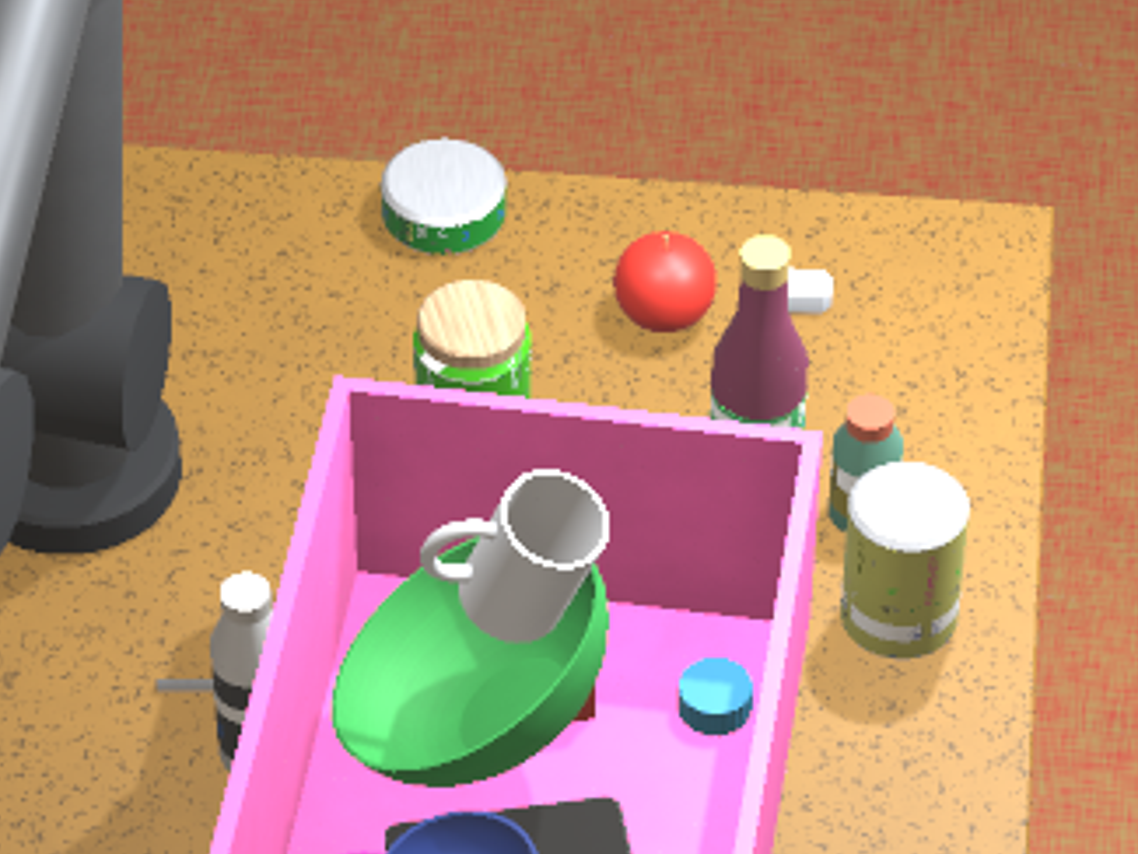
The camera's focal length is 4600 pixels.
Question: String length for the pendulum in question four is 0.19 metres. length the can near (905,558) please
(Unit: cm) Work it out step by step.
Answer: Distance from the camera ≈ 285.2 cm
Opposite edges: (896, 657), (912, 462)
Span in pixels = √((912 − 896)² + (657 − 462)²) = 196 px
Physical span = distance from the camera × span in pixels ÷ focal length = 285.2 × 196 ÷ 4600 = 12.2 cm
